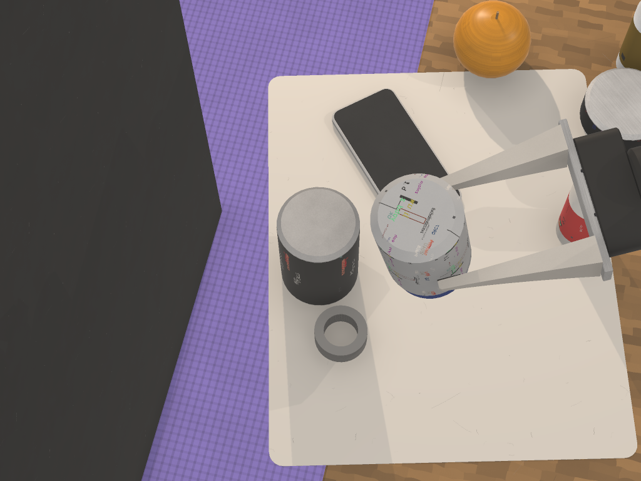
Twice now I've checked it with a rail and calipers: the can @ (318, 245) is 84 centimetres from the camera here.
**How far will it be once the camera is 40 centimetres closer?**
44 centimetres

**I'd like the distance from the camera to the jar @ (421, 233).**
roughly 64.7 centimetres

